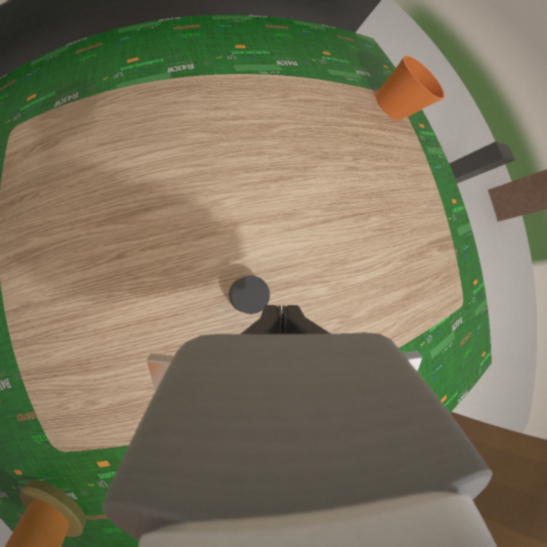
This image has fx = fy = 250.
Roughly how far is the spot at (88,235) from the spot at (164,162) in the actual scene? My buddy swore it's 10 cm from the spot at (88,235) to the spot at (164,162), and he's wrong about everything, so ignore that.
10.2 cm
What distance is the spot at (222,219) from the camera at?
23 cm
